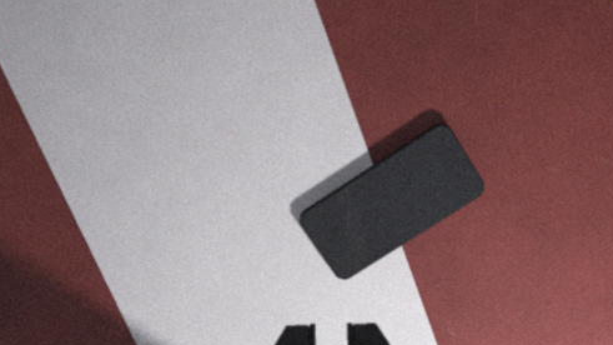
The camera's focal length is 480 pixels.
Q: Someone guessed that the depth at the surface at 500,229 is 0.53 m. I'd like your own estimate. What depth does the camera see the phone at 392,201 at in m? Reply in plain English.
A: Depth: 0.41 m.
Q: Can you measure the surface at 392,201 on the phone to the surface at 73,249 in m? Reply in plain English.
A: Just about 0.288 m.
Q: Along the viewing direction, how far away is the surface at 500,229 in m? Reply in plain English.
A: Its depth is about 0.421 m.
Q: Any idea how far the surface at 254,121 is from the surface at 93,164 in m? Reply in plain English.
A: Roughly 0.144 m in a straight line.
